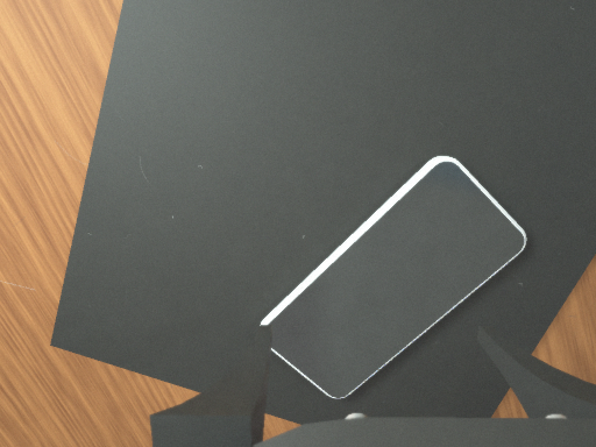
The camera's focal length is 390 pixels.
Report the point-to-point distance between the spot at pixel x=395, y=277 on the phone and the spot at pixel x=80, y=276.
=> Around 18.5cm
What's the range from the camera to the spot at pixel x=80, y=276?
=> Around 23.5cm
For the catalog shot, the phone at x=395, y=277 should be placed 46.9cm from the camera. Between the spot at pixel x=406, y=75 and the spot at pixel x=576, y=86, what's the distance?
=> Around 8.6cm
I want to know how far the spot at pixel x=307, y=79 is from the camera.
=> Around 20cm
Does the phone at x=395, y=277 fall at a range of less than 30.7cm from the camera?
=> Yes
